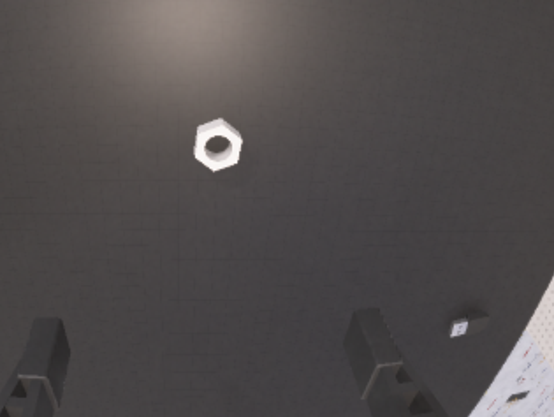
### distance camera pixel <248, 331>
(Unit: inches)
10.6 inches

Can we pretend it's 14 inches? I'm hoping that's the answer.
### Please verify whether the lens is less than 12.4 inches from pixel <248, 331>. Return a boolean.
True

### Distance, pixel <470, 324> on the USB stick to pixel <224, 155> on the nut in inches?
8.5 inches

